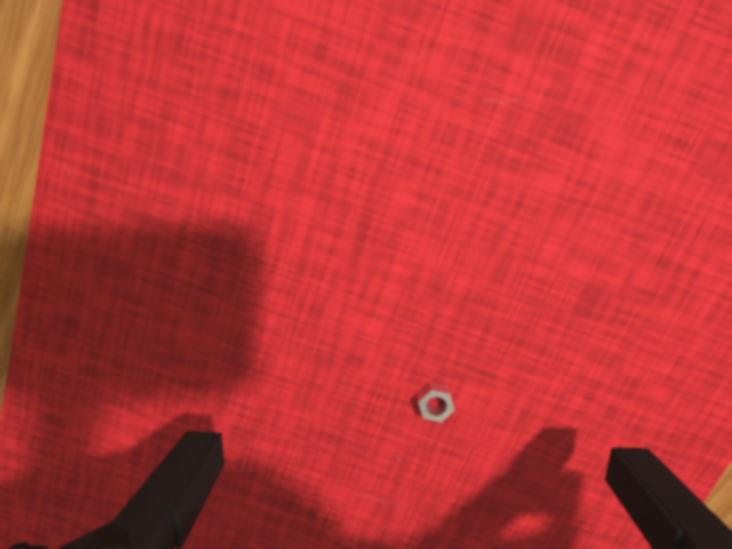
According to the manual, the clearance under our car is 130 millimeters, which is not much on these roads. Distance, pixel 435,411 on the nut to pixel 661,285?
approximately 74 millimeters
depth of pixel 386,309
approximately 126 millimeters
